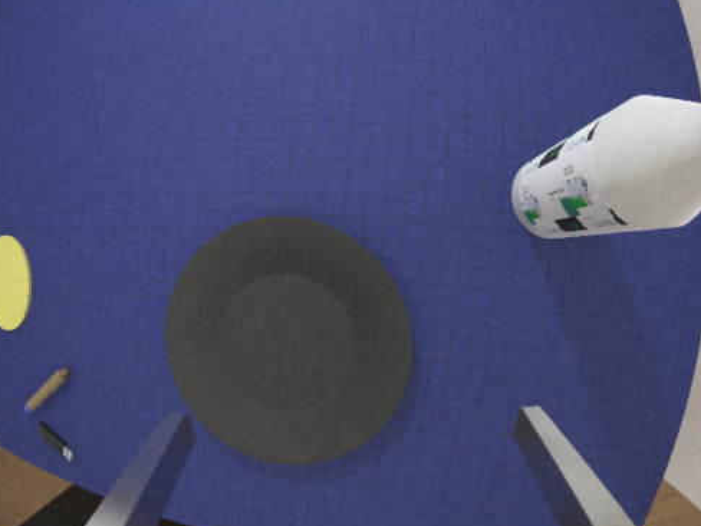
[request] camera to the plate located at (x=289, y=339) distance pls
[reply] 258 mm
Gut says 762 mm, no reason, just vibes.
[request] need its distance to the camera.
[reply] 258 mm
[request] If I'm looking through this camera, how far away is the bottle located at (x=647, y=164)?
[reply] 109 mm
